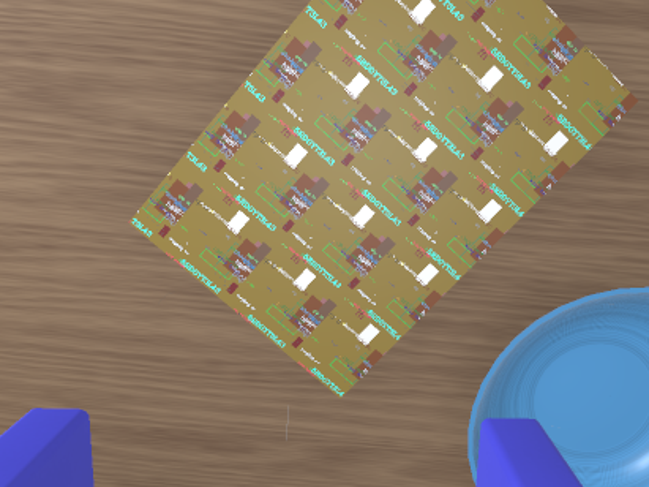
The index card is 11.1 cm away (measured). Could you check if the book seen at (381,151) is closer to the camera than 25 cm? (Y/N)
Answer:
N
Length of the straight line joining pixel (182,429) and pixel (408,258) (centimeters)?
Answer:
20.3
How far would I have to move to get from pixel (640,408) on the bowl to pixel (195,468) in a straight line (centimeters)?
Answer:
30.9
